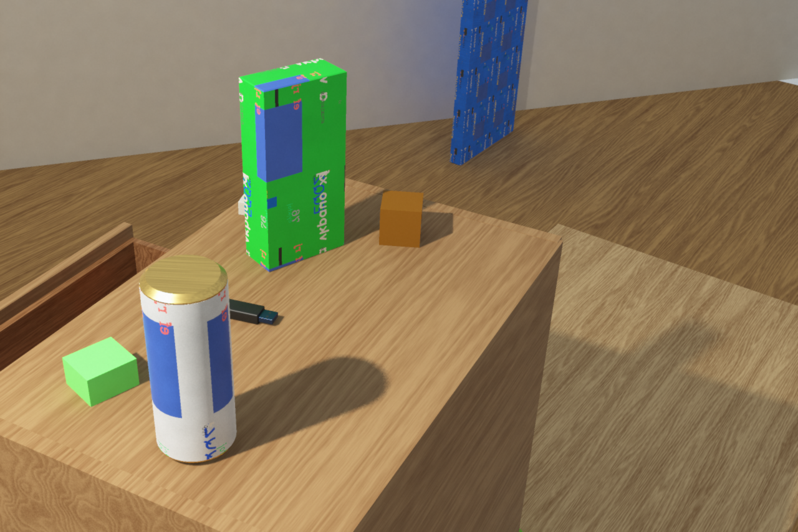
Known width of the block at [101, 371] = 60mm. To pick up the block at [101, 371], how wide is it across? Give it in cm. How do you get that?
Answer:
True size ~ 6.0 cm, as given
So the width is 6.0 cm.
